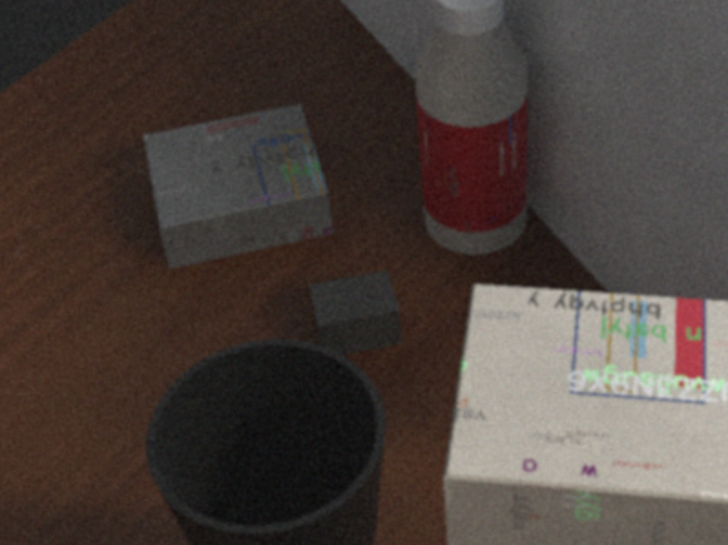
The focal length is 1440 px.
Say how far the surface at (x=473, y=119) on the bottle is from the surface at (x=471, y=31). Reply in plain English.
That's roughly 4.2 centimetres.

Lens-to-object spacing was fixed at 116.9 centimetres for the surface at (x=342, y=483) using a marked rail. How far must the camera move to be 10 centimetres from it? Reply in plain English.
That would be 106.9 centimetres.

